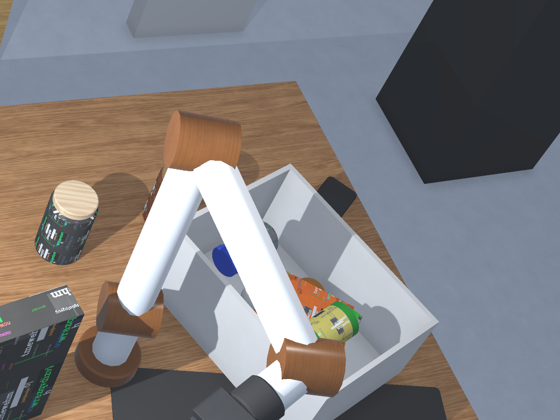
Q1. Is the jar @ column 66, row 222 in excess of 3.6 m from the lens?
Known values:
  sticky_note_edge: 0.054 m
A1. no

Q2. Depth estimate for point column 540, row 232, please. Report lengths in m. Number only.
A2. 4.2

